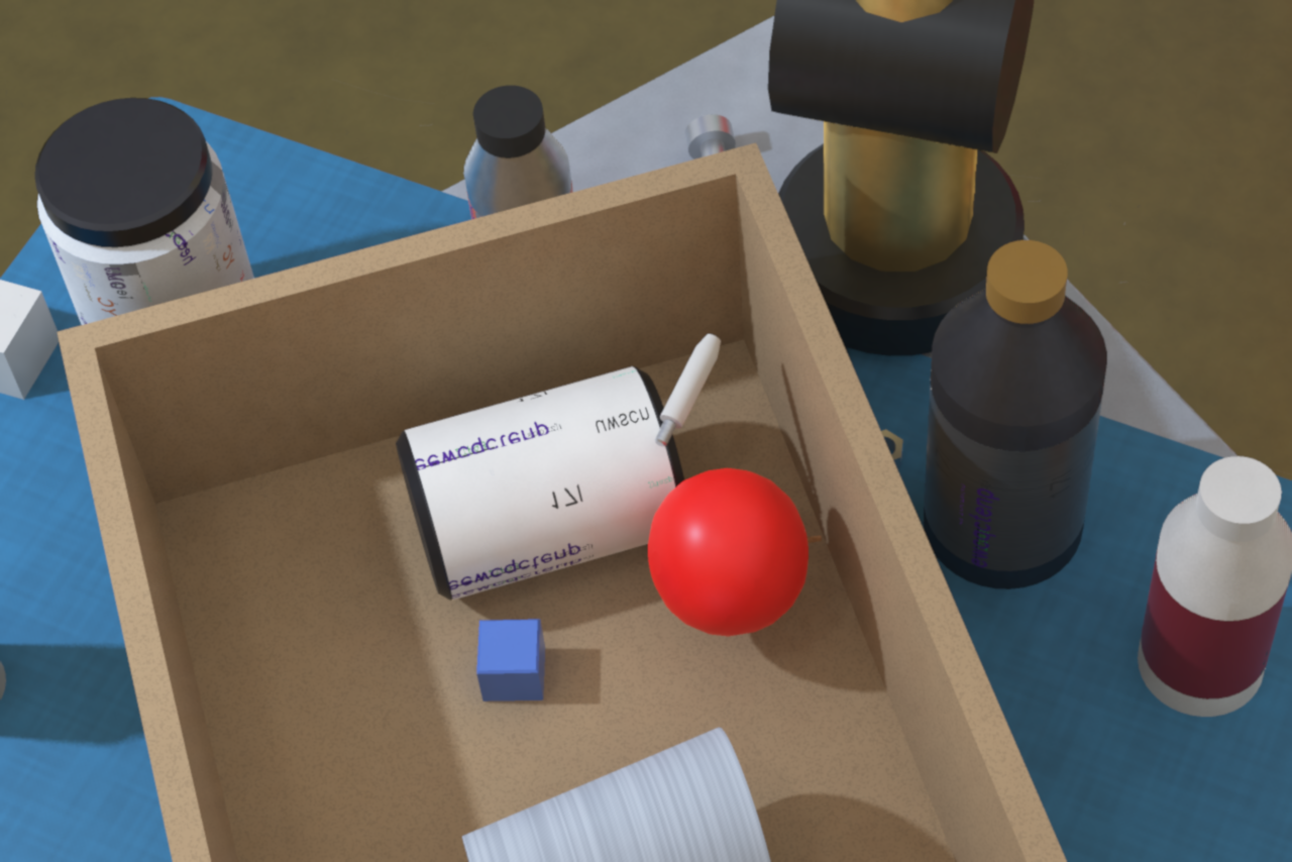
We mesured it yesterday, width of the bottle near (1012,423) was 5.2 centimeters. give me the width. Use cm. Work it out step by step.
Real span = 5.2 cm (from the question)
No estimate is needed, so the answer is 5.2 cm.
